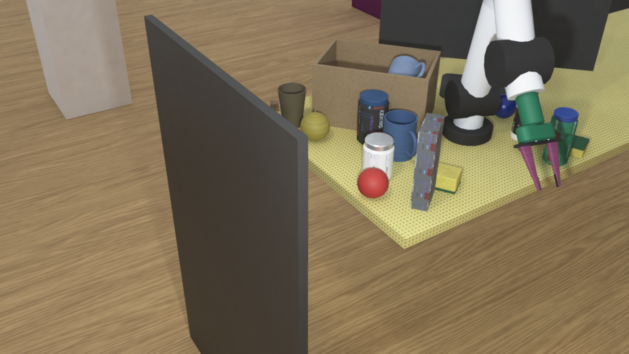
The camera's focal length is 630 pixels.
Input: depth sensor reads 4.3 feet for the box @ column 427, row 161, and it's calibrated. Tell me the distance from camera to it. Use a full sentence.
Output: The distance from the camera to the box @ column 427, row 161 is 4.3 feet.
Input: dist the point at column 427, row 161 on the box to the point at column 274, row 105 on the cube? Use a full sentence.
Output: Going straight from the point at column 427, row 161 on the box to the point at column 274, row 105 on the cube covers 1.9 feet.
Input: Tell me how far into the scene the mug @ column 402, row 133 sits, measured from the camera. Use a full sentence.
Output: The distance from the camera to the mug @ column 402, row 133 is 4.9 feet.
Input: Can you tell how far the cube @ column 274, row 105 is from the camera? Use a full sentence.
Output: The distance between the lens and the cube @ column 274, row 105 is 5.8 feet.
